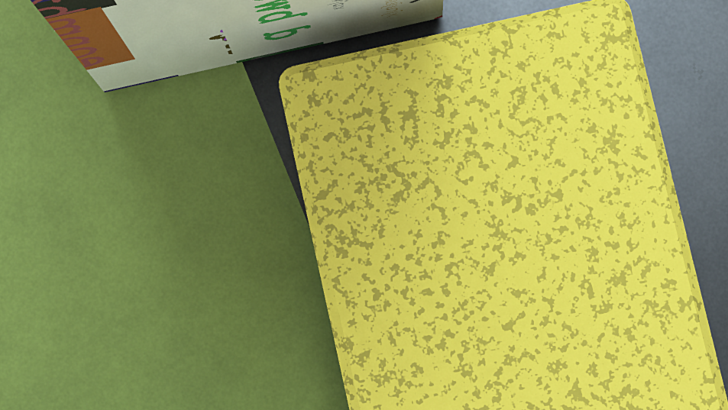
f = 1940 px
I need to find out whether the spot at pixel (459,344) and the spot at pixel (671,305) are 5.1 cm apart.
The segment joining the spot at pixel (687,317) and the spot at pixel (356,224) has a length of 6.5 cm.
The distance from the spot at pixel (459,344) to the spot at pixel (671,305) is 4.1 cm.
